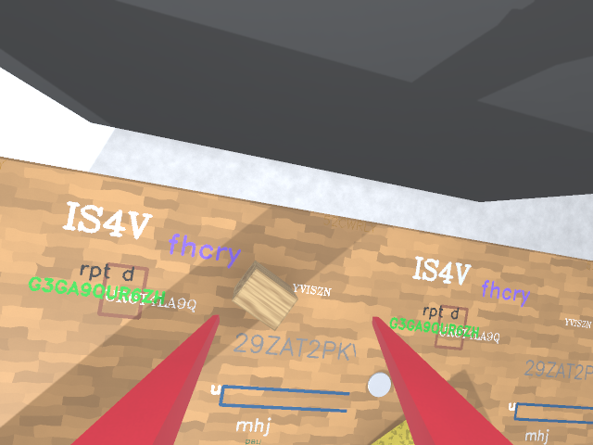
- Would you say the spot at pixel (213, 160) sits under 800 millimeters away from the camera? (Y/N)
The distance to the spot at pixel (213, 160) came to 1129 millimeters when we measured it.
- N
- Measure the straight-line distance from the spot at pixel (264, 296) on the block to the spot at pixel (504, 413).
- approximately 306 millimeters
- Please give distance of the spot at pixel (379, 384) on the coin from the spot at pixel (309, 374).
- approximately 72 millimeters
